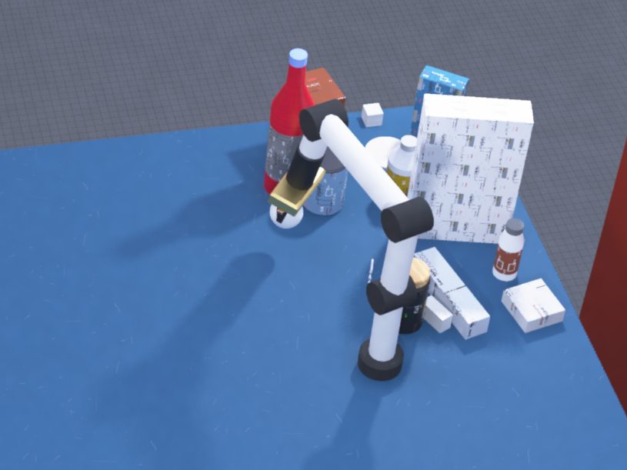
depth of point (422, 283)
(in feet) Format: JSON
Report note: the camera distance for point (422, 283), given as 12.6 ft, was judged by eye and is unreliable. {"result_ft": 10.3}
